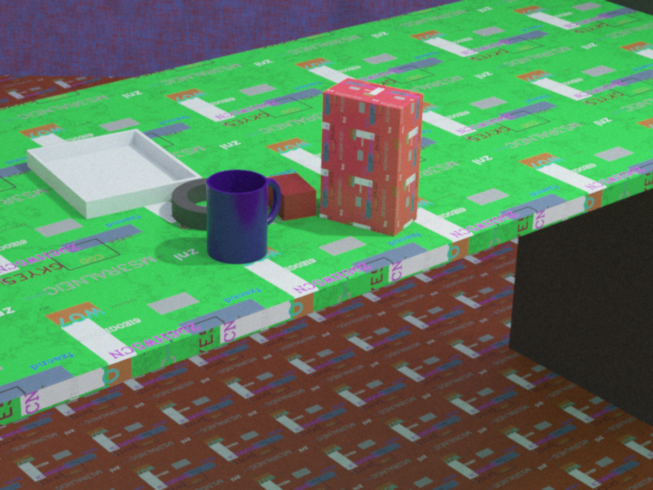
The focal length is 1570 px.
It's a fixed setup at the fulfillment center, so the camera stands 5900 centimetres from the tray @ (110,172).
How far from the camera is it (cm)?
It looks closer to 209 centimetres, so I'd double-check that 5900 centimetres.

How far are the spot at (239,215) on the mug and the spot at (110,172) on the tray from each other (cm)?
33 centimetres

